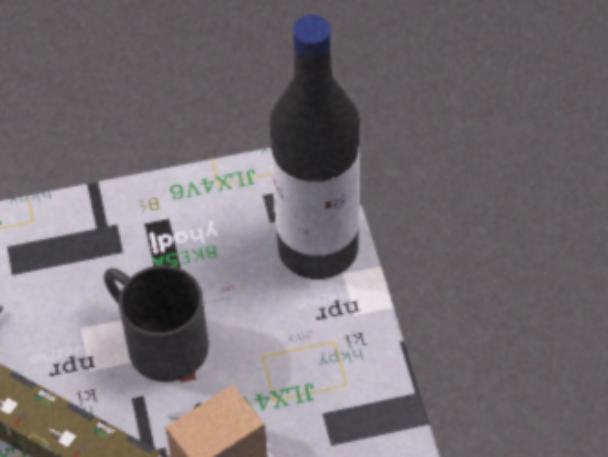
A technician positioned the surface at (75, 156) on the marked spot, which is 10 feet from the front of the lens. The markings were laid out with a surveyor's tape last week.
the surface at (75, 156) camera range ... 10 feet
